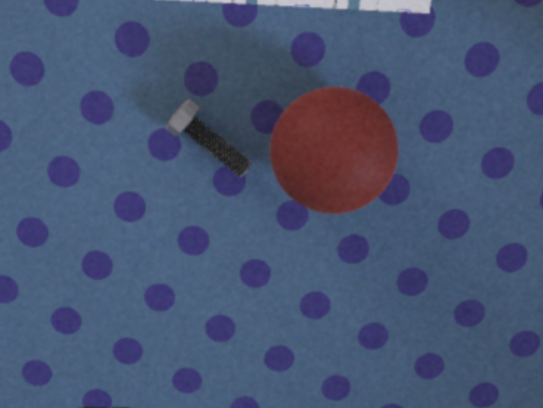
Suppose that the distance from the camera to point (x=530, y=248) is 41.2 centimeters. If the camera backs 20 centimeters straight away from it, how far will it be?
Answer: It works out to 61.2 centimeters.
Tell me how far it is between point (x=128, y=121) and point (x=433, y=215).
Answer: 18.8 centimeters
